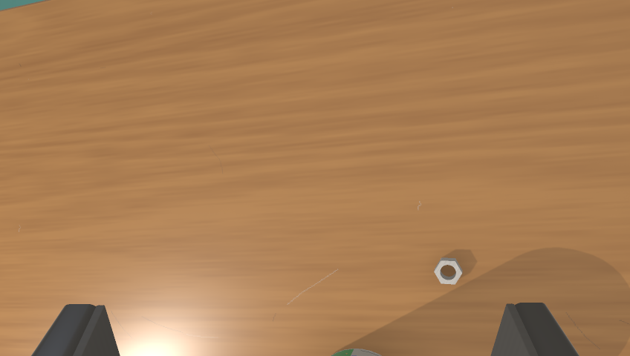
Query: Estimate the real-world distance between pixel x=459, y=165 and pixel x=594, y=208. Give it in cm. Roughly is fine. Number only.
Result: 9
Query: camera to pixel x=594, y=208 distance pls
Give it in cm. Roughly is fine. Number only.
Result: 32
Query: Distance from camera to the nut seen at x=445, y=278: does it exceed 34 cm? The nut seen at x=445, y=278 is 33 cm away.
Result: no
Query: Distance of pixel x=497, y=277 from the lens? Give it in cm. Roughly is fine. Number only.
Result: 33
